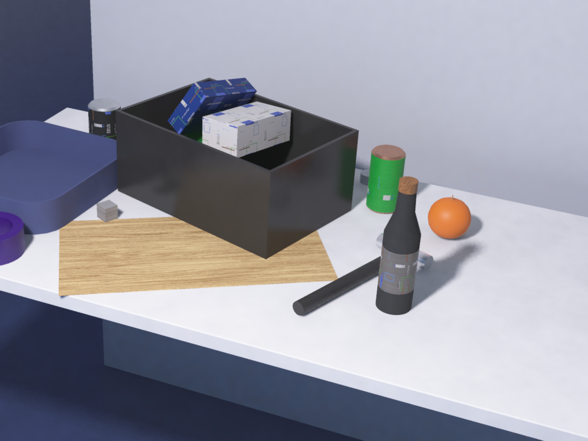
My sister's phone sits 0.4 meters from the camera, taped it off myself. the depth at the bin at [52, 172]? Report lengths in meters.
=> 2
